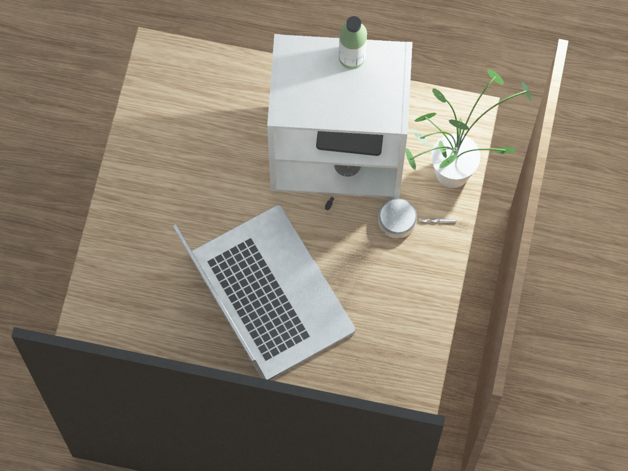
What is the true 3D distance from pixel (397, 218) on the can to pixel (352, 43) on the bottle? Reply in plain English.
The direct distance between pixel (397, 218) on the can and pixel (352, 43) on the bottle works out to 0.52 m.

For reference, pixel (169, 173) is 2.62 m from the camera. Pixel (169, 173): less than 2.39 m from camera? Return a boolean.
False

